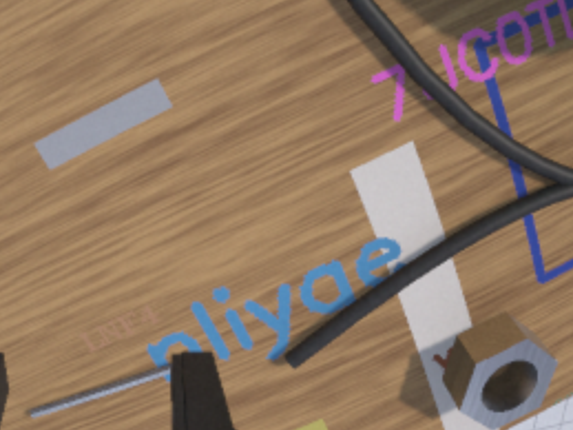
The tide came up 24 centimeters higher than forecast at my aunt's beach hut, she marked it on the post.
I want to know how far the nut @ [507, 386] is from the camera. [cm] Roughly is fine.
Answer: 23 centimeters
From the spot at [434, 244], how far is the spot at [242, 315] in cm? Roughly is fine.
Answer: 6 centimeters
